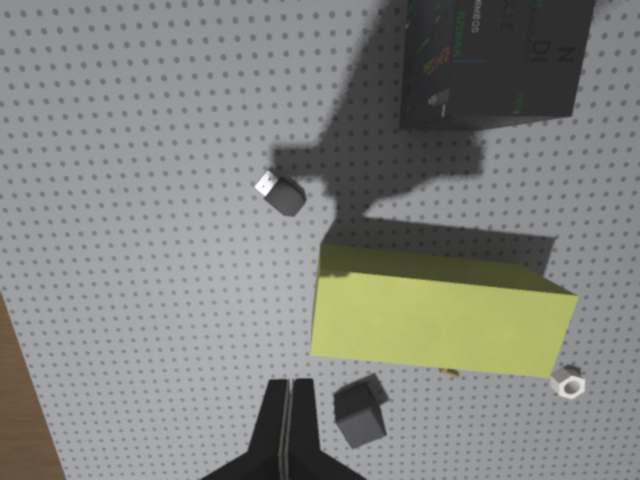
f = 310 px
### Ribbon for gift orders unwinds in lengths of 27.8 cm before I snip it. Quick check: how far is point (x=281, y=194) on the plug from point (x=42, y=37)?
Roughly 17.1 cm

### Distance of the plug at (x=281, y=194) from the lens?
Roughly 20.5 cm

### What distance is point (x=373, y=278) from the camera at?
Roughly 17.3 cm

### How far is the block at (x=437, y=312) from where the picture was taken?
Roughly 17.8 cm

